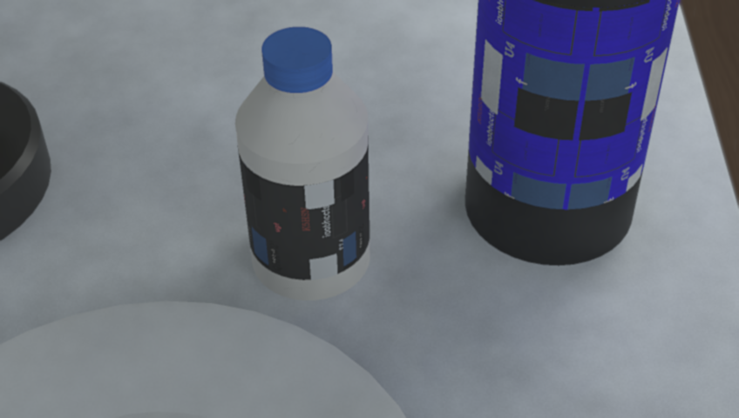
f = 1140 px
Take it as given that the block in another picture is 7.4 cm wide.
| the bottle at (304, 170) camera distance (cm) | 49.6 |
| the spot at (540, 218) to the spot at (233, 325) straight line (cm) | 15.5 |
